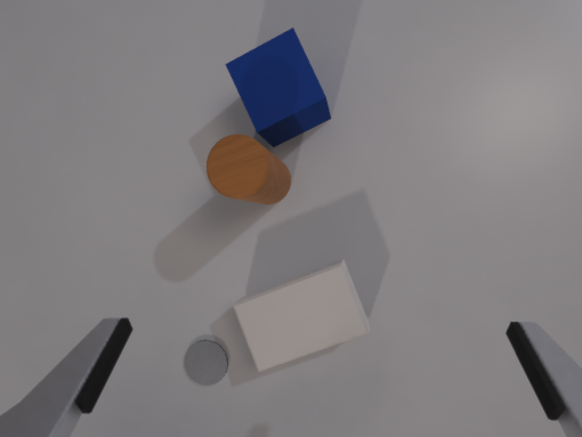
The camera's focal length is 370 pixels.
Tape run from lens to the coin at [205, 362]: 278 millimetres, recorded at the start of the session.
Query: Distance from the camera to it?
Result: 278 millimetres
